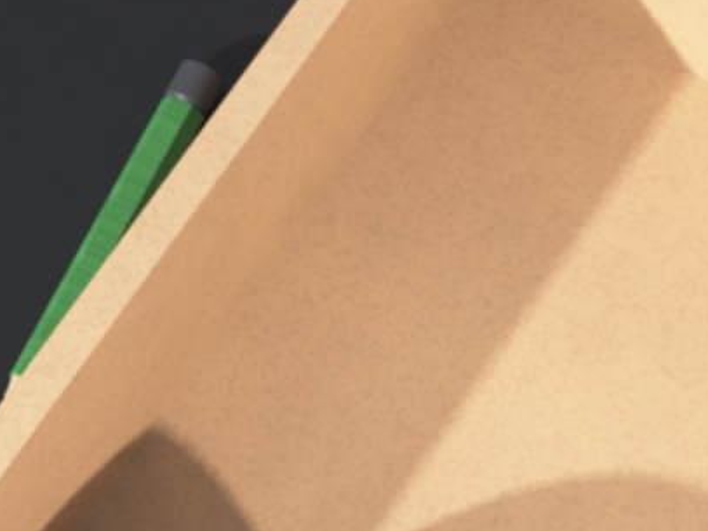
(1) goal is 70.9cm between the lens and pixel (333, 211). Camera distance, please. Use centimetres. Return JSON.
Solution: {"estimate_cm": 64}
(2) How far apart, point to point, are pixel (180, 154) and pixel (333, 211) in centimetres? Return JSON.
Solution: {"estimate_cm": 3.6}
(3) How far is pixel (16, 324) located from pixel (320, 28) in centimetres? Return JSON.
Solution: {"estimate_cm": 10.7}
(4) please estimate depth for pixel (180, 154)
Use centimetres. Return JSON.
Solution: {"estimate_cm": 64.2}
